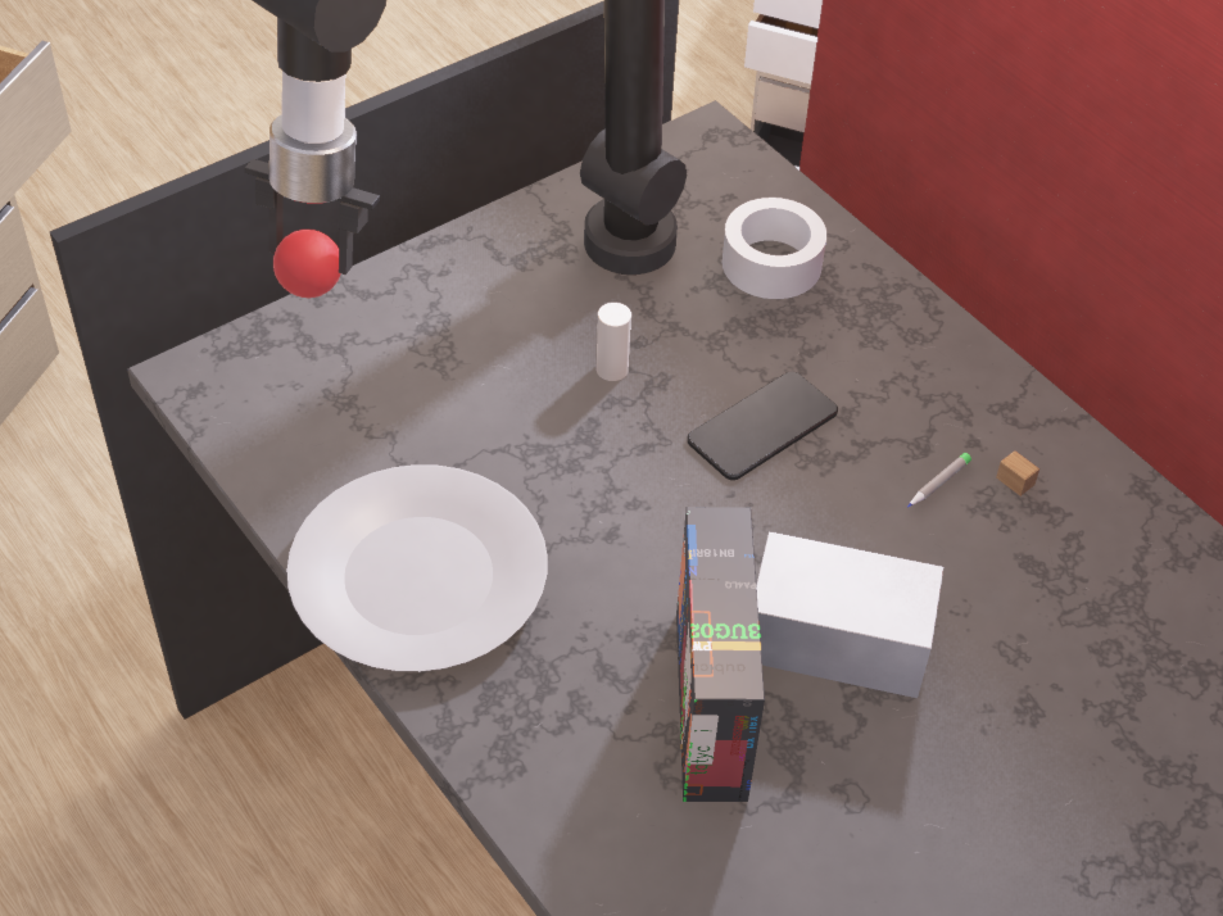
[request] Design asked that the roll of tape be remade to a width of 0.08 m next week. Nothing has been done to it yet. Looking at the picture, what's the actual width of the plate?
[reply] around 0.24 m
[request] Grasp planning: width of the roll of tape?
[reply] around 0.11 m
